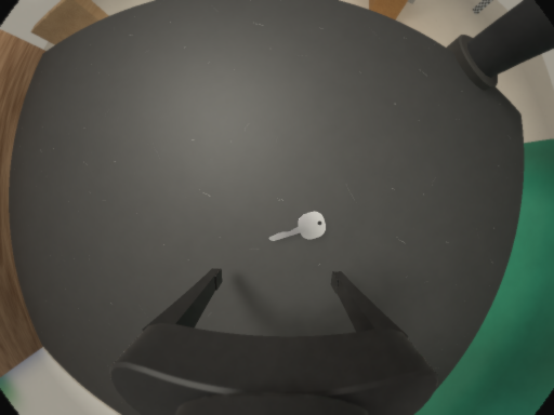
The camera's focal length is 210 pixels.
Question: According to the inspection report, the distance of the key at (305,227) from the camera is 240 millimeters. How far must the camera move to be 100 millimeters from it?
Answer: 140 millimeters

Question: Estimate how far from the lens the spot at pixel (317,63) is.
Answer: 225 millimeters

